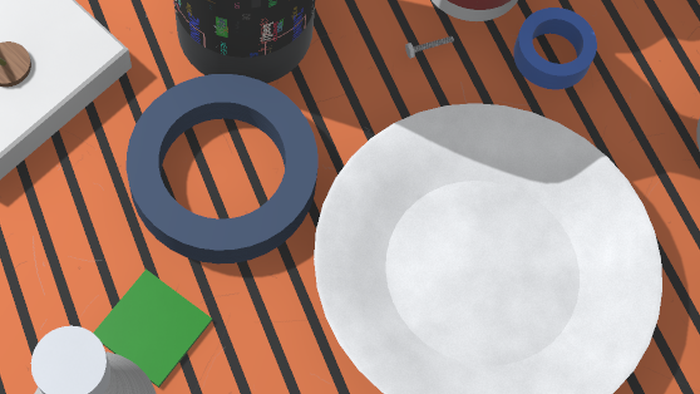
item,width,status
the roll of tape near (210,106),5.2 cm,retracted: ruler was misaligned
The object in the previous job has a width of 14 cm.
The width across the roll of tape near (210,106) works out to 11.3 cm.
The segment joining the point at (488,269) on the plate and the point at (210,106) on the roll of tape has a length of 19.3 cm.
